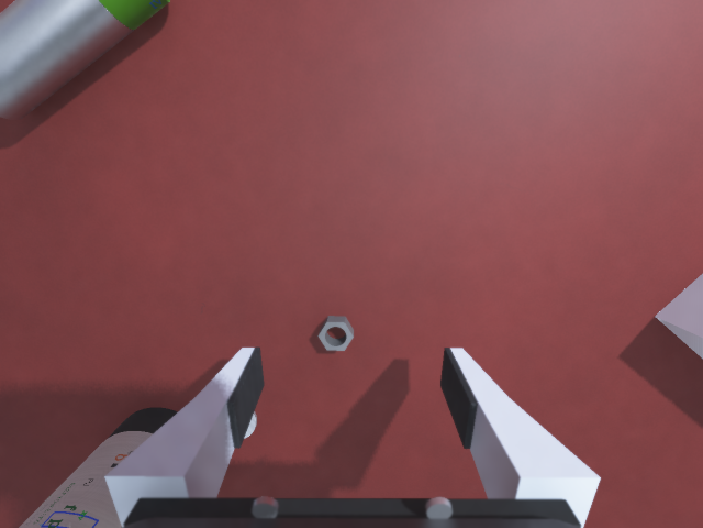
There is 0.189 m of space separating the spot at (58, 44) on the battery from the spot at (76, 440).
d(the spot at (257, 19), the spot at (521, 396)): 0.205 m
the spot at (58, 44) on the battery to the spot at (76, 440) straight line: 0.189 m
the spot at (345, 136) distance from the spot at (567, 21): 0.094 m
